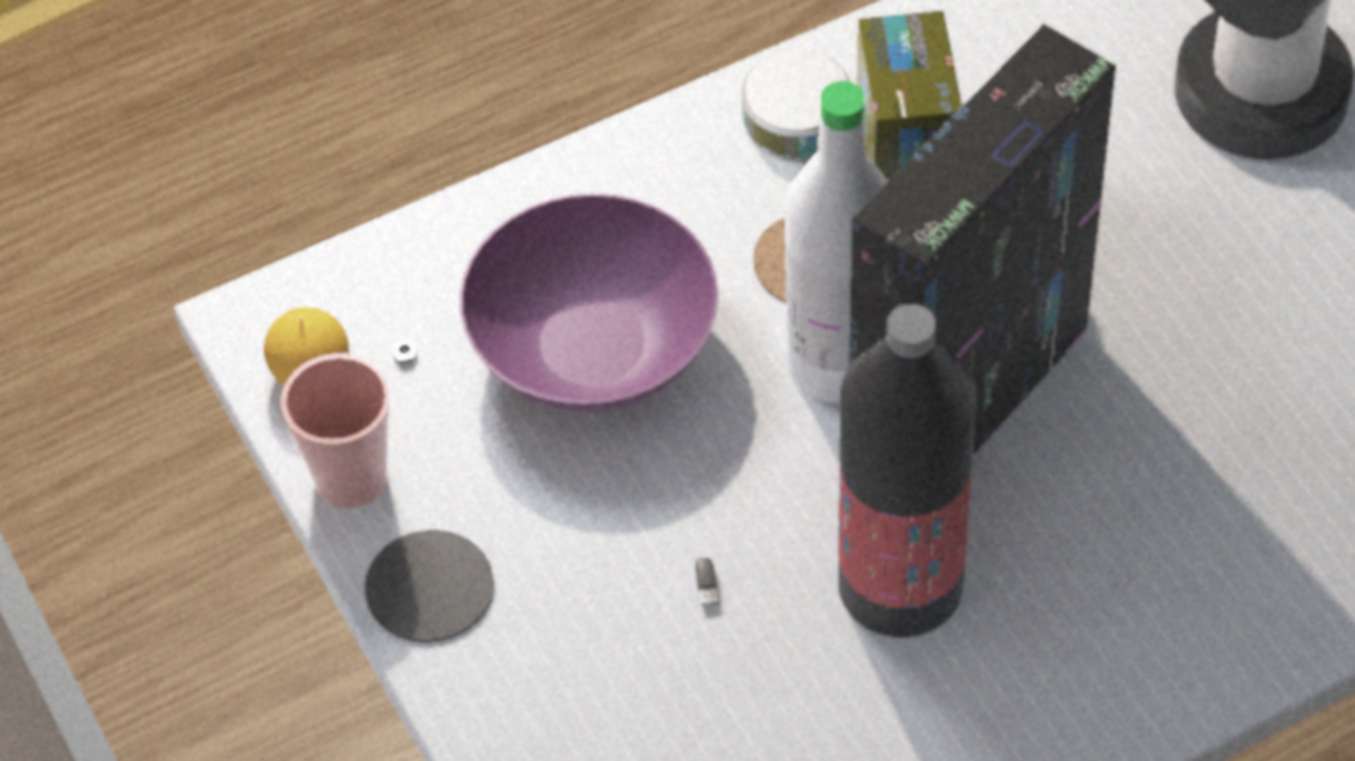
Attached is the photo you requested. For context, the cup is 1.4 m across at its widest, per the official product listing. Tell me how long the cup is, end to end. approximately 0.11 m
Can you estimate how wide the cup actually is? 1.4 m can't be right. It looks like about 0.07 m.
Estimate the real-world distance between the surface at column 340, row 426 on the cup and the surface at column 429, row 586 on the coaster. approximately 0.14 m
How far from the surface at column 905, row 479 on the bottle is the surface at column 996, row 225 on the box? approximately 0.18 m
